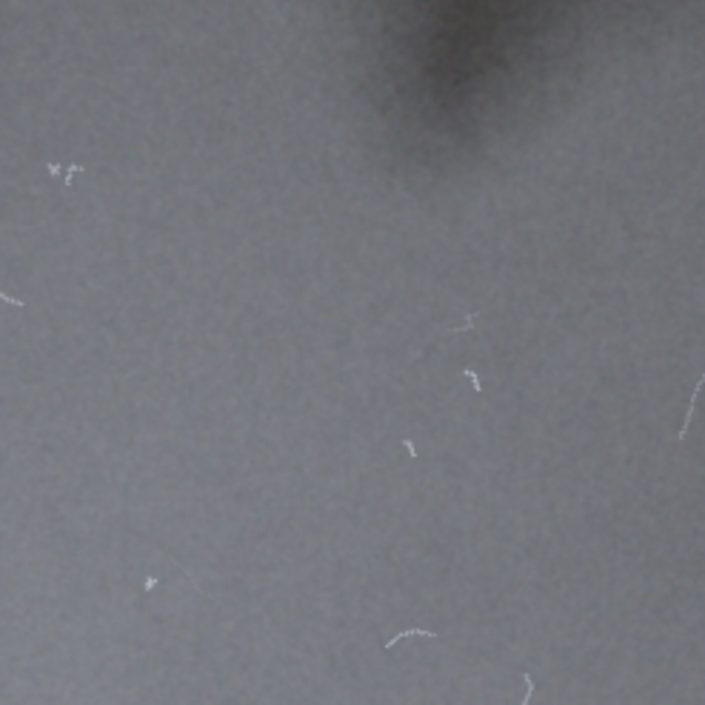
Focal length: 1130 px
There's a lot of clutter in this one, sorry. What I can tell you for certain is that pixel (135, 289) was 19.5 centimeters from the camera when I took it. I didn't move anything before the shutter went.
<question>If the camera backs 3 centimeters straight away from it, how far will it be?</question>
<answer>22.5 centimeters</answer>
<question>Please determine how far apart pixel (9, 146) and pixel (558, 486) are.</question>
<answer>Around 10.6 centimeters</answer>
